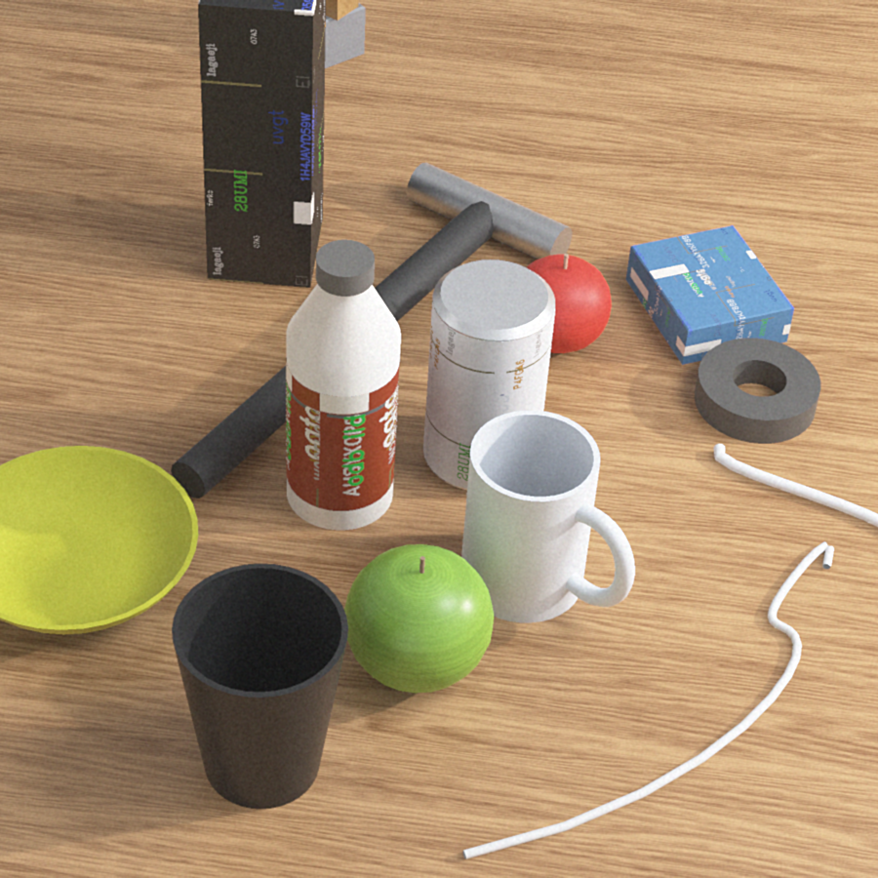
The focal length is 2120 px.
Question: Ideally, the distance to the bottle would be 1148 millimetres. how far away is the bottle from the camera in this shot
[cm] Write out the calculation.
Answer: Actual size ≈ 5.8 cm
Edges: (287, 384), (397, 384)
Size in the image = 397 - 287 = 110 px
Distance = focal length × actual size / size in the image = 2120 × 5.8 / 110 = 111.8 cm
